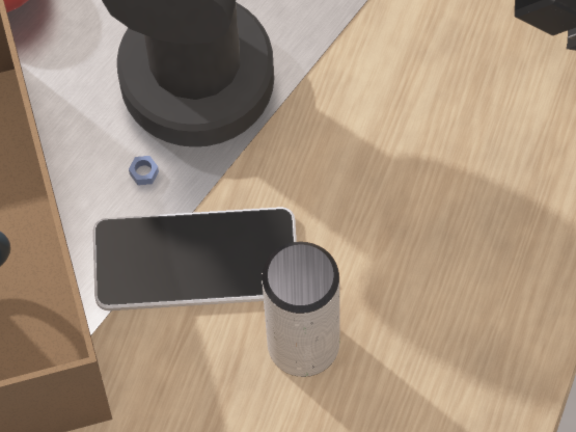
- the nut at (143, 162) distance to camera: 1.77m
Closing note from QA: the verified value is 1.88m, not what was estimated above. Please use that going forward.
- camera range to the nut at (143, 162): 1.88m
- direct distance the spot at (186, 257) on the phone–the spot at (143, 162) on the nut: 0.09m
